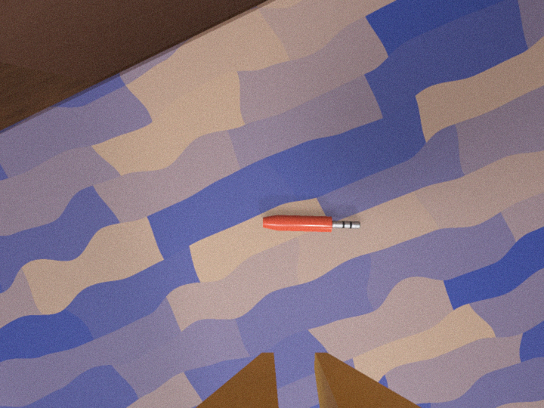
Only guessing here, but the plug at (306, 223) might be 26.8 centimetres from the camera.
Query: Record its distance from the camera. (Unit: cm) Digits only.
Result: 20.3
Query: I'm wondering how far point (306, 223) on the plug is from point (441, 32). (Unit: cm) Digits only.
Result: 10.7
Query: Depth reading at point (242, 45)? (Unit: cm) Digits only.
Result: 19.6
